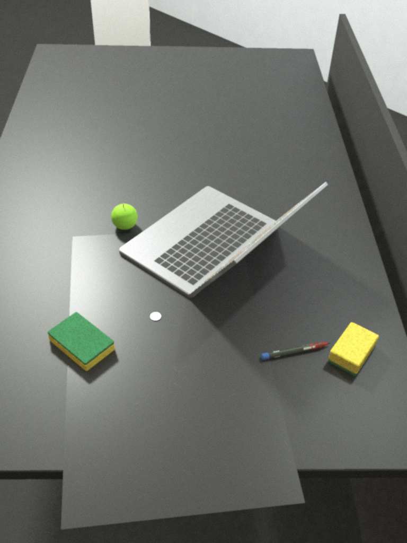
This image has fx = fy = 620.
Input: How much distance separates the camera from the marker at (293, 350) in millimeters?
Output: roughly 1174 millimetres
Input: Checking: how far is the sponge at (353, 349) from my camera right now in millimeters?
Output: roughly 1153 millimetres
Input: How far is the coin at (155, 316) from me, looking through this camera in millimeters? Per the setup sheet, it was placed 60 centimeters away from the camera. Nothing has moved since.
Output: 600 millimetres
